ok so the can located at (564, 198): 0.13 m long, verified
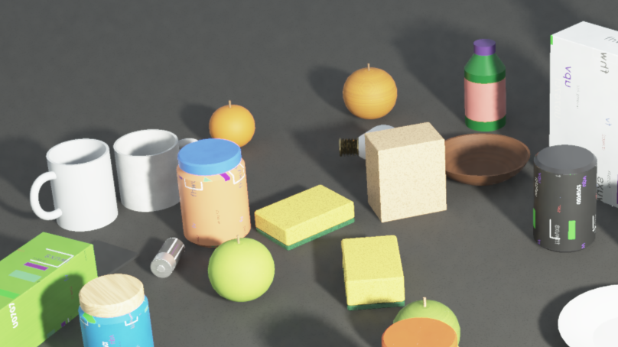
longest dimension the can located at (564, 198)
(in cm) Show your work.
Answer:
Physical size ≈ 13.0 cm (from the question)
There's nothing to calculate: the length is 13.0 cm.
